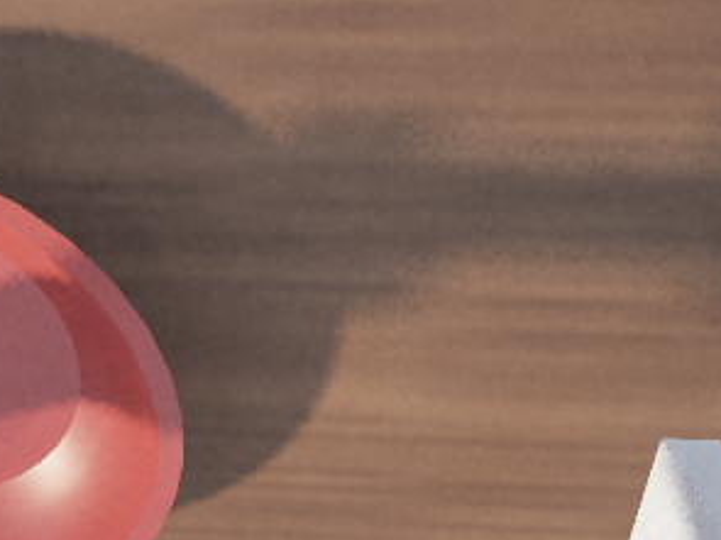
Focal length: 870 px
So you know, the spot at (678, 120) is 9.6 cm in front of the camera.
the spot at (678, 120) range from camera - 9.6 cm
